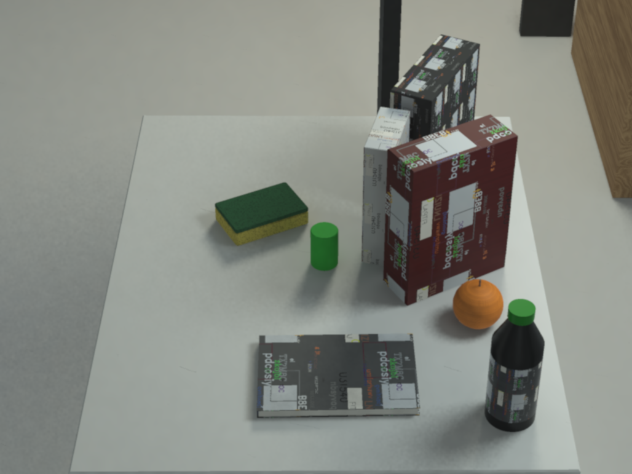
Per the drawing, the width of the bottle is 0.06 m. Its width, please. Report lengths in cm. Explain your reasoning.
Actual size ≈ 6.0 cm, as given
No estimate is needed, so the answer is 6.0 cm.
